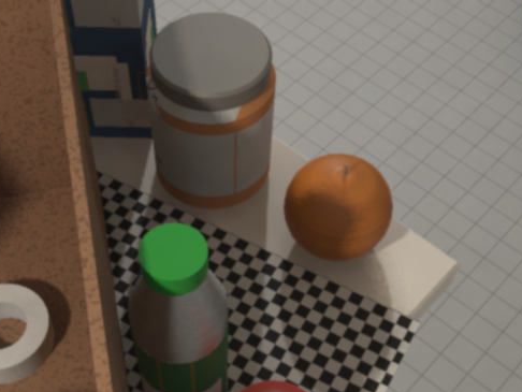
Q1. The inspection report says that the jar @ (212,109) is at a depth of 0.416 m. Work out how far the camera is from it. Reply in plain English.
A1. 0.416 m from the camera.

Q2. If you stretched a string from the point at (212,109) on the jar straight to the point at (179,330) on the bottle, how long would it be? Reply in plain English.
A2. 0.138 m

